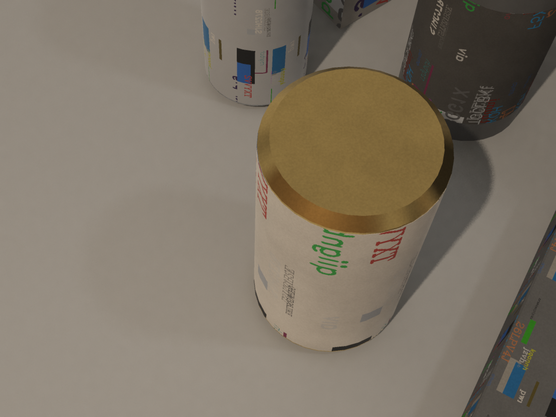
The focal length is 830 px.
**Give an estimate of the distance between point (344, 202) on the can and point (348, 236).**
Around 1.1 centimetres.

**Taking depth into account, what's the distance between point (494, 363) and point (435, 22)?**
roughly 15 centimetres

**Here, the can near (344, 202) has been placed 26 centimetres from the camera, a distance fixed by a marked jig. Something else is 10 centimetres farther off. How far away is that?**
It works out to 36 centimetres.

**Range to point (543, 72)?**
The camera is 44 centimetres from point (543, 72).

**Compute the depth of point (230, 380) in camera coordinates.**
It's 35.5 centimetres away.

